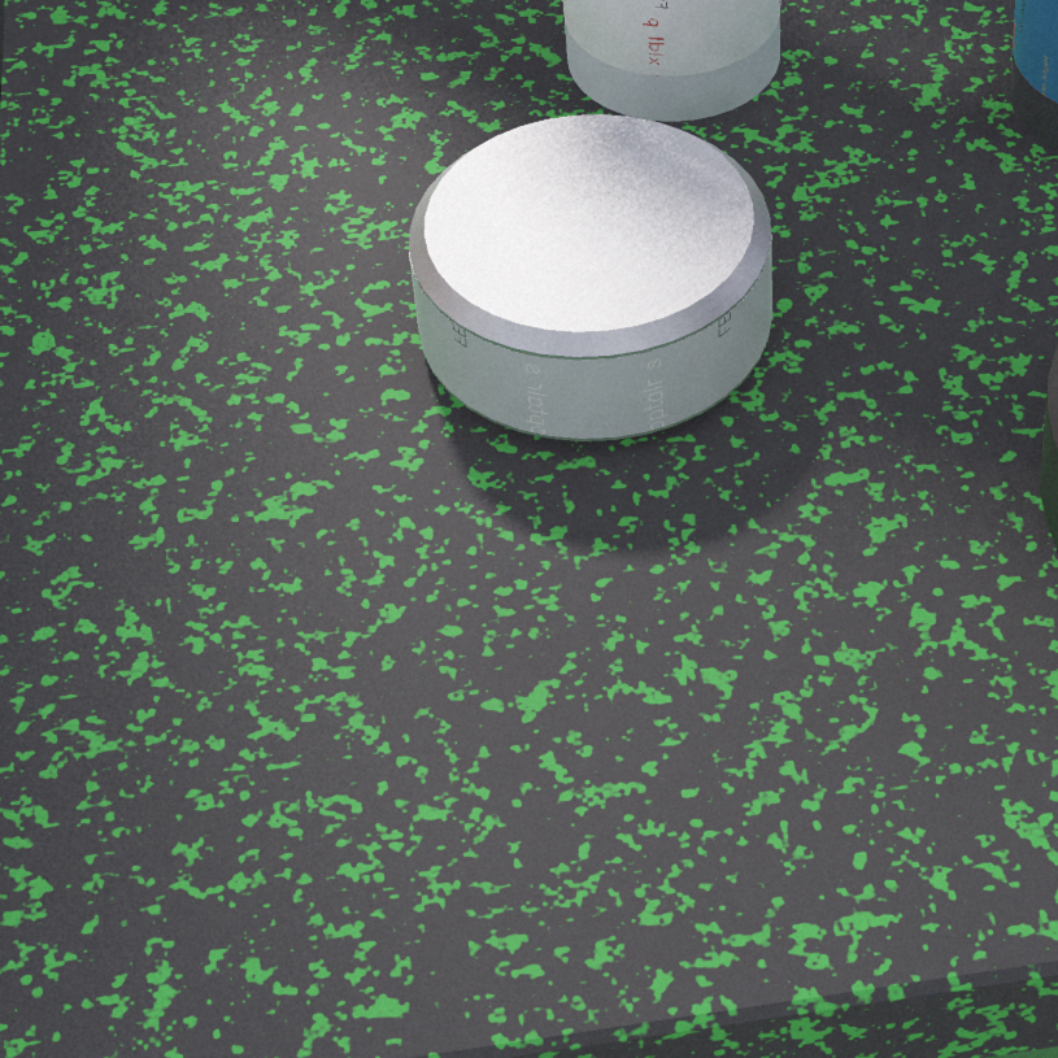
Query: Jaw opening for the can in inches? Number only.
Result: 3.3
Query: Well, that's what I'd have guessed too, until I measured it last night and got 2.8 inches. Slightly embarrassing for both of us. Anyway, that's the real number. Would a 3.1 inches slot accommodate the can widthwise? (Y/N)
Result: Y.
